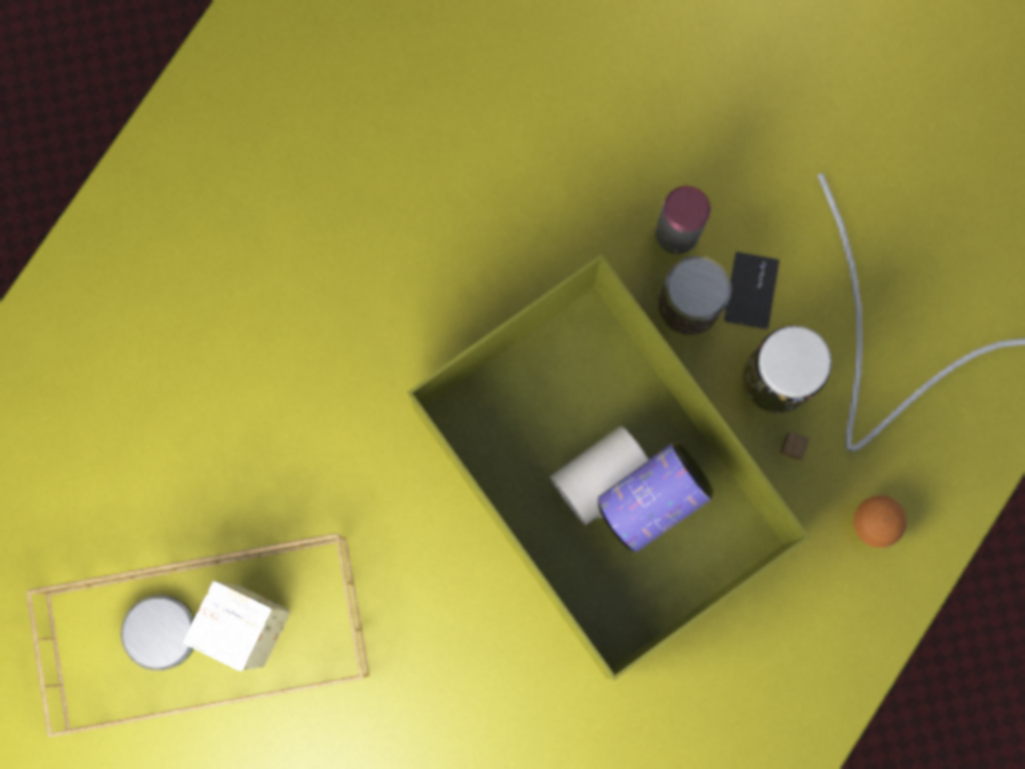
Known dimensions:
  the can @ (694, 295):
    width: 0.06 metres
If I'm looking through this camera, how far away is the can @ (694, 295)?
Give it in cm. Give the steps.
Actual span = 6.0 cm (from the question)
Edges: (665, 281), (722, 309)
Span in the image = √((722 − 665)² + (309 − 281)²) = 64 px
Focal length ≈ 1860 px
Distance = focal length × actual span / span in the image = 1860 × 6.0 / 64 = 174.4 cm
